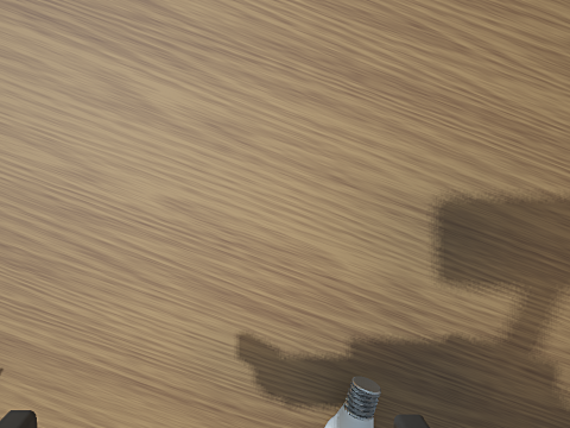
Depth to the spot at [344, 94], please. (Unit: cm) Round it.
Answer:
The camera depth at the spot at [344, 94] is 20 centimetres.
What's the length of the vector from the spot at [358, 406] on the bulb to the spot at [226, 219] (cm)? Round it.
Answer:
Taking depth into account, the spot at [358, 406] on the bulb and the spot at [226, 219] are 10 centimetres apart.
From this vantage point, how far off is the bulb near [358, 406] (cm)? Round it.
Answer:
The bulb near [358, 406] has a depth from the camera of 20 centimetres.
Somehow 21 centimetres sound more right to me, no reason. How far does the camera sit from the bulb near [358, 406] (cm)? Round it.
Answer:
In camera coordinates, the bulb near [358, 406] has a depth of 20 centimetres.
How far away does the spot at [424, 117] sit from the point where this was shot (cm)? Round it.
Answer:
The distance between the lens and the spot at [424, 117] is 20 centimetres.
